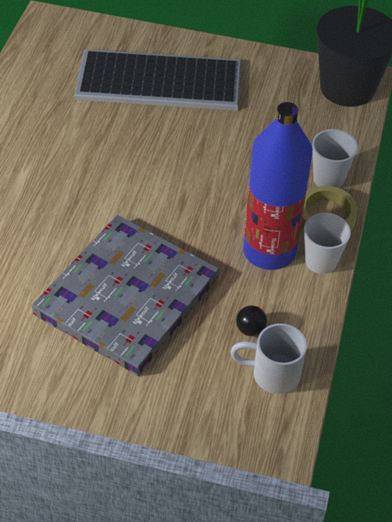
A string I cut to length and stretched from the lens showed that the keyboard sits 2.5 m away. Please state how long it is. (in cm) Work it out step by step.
Distance ≈ 250.0 cm (your figure)
Endpoints: (78, 74), (239, 85)
Apparent span = √((239 - 78)² + (85 - 74)²) = 161 px
Focal length ≈ 1010 px
True span = distance × apparent span / focal length = 250.0 × 161 / 1010 = 39.9 cm
